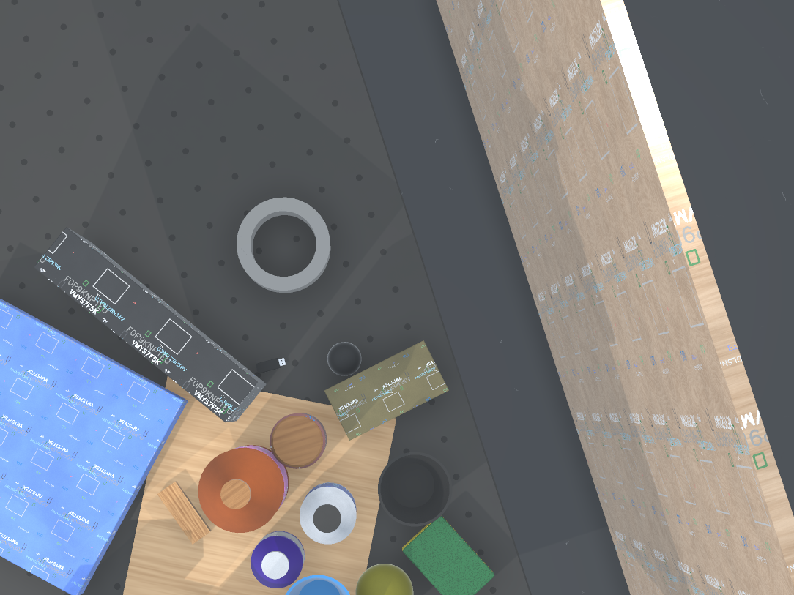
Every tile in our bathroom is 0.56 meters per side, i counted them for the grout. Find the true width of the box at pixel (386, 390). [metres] about 0.06 m
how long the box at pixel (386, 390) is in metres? about 0.13 m
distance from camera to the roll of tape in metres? about 2.24 m
